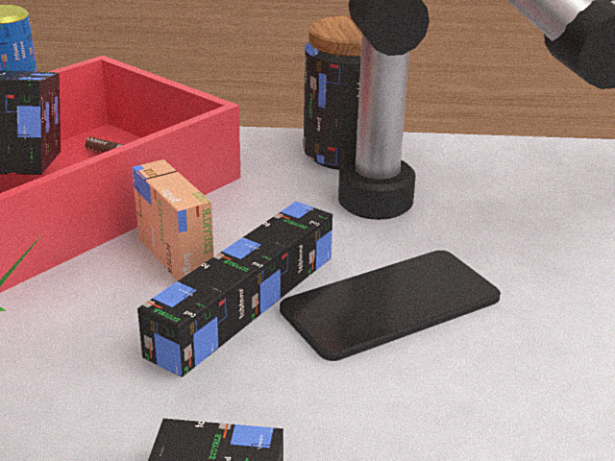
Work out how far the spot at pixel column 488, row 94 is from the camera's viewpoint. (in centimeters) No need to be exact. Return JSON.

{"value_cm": 279}

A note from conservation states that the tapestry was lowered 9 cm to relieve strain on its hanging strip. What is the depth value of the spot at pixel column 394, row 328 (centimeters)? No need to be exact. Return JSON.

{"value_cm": 61}

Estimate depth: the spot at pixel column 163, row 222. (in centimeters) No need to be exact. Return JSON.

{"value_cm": 66}

